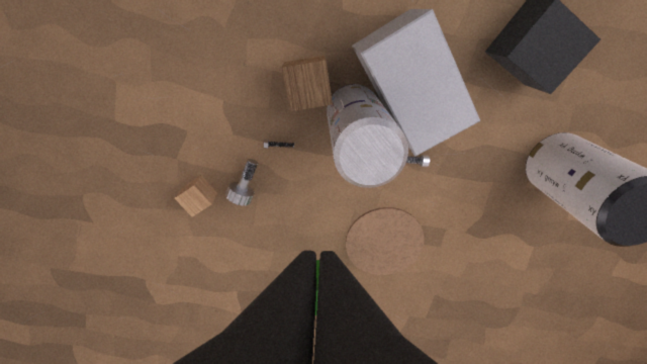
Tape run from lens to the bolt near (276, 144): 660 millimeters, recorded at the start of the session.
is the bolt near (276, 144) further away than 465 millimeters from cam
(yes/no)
Yes.
